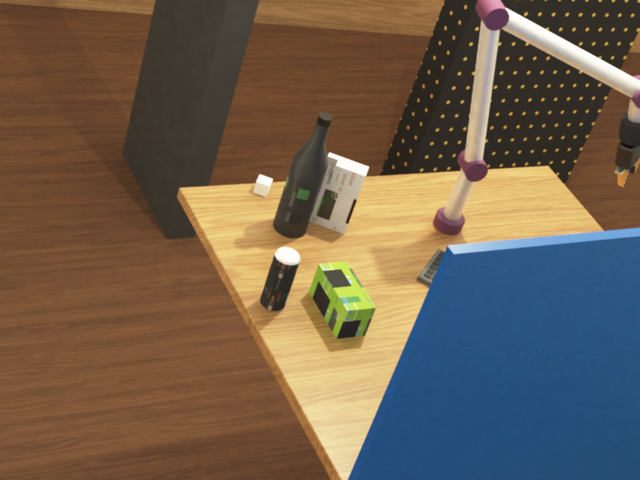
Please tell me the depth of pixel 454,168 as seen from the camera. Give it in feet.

15.4 ft

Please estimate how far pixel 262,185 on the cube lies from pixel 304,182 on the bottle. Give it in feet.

0.6 ft

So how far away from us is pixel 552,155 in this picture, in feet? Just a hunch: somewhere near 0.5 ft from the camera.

16 ft

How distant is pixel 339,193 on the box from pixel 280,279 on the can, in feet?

1.1 ft

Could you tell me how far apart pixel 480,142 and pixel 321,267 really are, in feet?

1.6 ft

